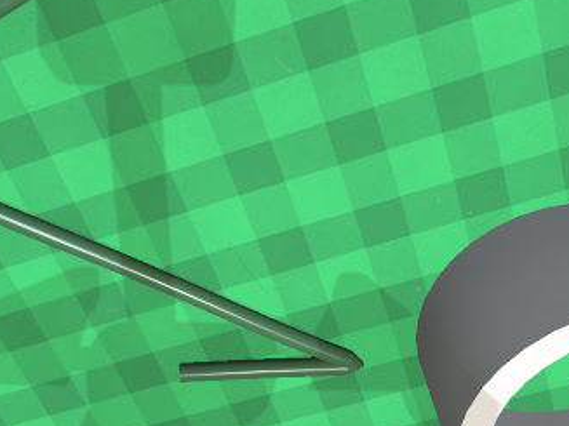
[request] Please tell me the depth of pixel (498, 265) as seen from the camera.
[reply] 220 millimeters
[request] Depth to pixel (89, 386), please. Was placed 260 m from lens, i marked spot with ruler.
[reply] It looks closer to 255 millimeters, so I'd double-check that 260 m.
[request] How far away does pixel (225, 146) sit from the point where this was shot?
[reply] 213 millimeters
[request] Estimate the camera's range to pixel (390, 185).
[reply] 223 millimeters
